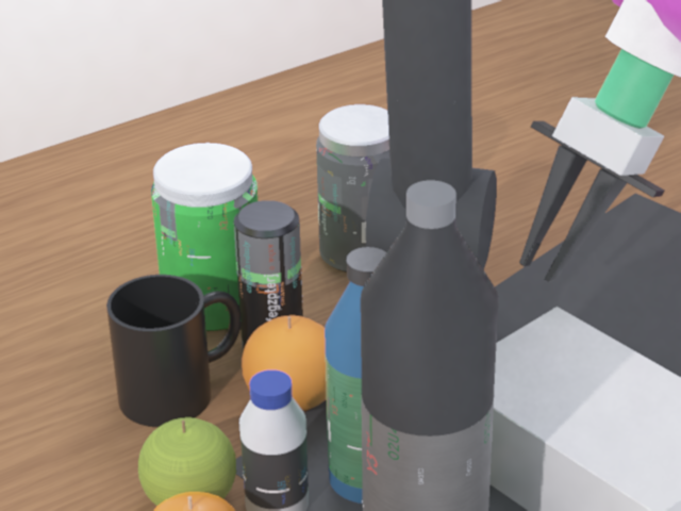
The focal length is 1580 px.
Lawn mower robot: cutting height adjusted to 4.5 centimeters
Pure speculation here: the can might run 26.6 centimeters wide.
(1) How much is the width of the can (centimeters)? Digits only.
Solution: 5.2
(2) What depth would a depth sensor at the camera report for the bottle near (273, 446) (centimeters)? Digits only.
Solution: 113
